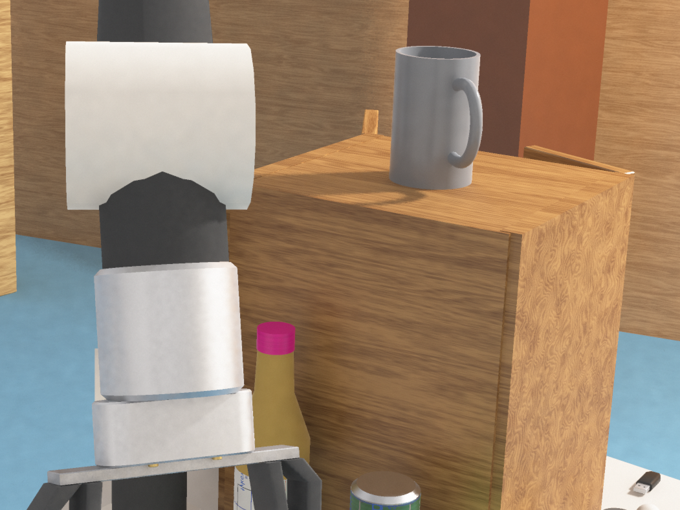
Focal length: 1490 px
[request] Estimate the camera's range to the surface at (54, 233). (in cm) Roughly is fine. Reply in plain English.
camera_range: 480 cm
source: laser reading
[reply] You said it's 480 cm.
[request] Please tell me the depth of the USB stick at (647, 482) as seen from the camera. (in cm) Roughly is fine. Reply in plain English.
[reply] 145 cm from the camera.
